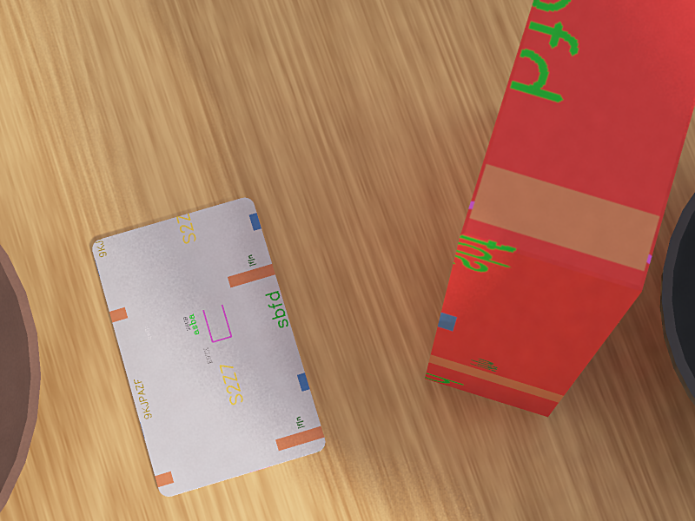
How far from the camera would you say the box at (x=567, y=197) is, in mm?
380 millimeters

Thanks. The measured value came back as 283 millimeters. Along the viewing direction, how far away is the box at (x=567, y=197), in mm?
283 millimeters

